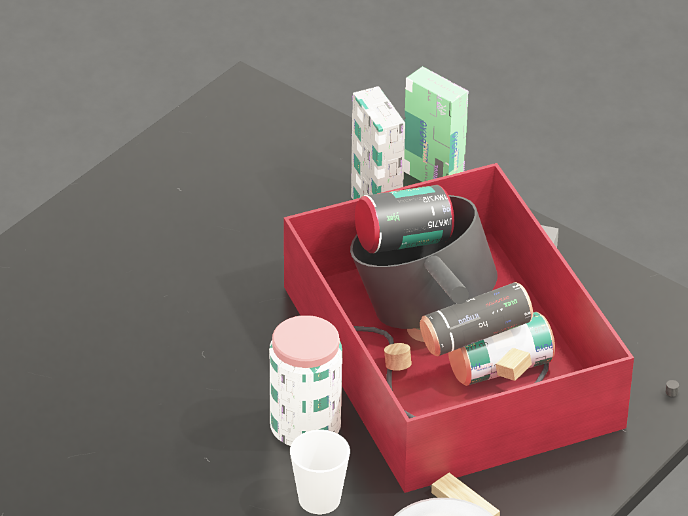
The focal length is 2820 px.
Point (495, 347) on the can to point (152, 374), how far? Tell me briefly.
About 1.4 feet apart.
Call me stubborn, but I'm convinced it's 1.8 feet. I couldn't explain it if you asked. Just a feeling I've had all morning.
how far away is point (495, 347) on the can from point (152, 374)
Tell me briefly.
Just about 1.4 feet.
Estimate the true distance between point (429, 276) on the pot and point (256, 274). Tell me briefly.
Around 0.9 feet.
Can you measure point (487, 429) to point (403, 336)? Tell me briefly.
Estimated: 0.9 feet.
